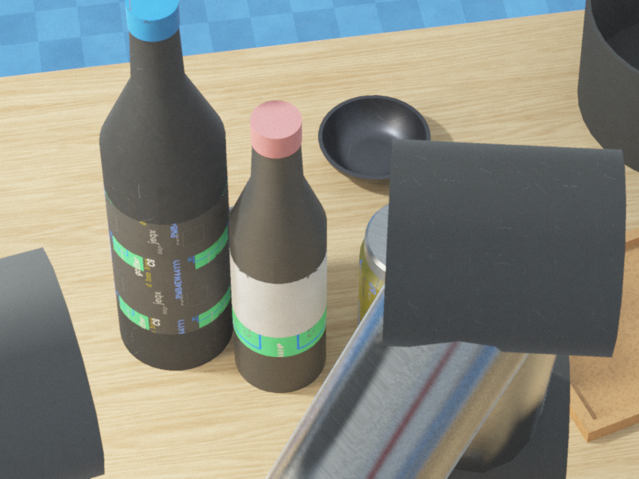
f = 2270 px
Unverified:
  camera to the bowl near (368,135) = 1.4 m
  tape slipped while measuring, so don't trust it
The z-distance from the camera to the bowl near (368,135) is 1.6 m.
